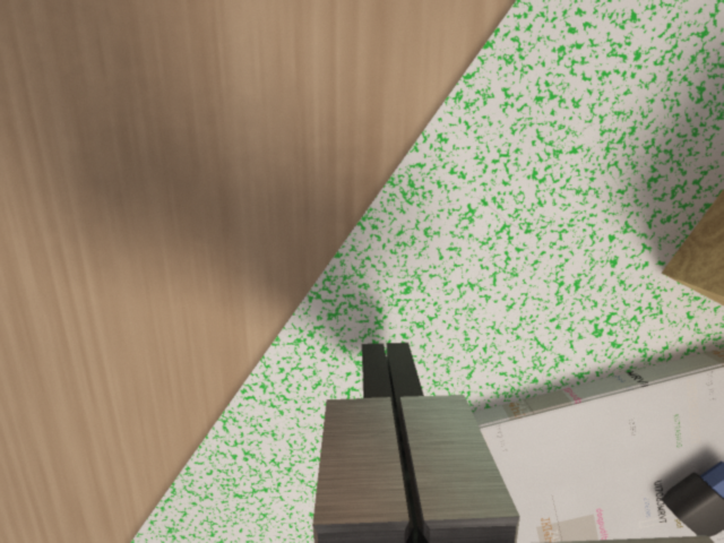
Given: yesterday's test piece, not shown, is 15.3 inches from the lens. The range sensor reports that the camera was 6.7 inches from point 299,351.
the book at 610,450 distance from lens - 6.7 inches
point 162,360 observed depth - 6.9 inches
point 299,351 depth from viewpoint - 6.7 inches
